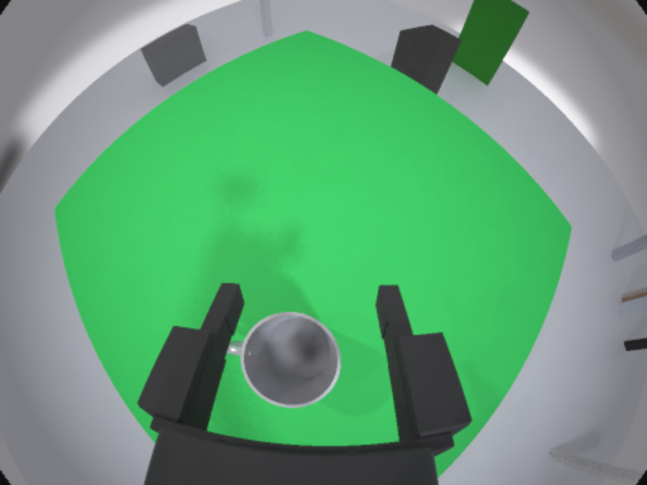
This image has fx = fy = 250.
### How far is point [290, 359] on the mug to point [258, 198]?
About 24.5 centimetres.

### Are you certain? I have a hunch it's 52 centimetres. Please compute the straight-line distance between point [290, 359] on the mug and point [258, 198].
About 24.5 centimetres.

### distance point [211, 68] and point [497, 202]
About 254.5 centimetres.

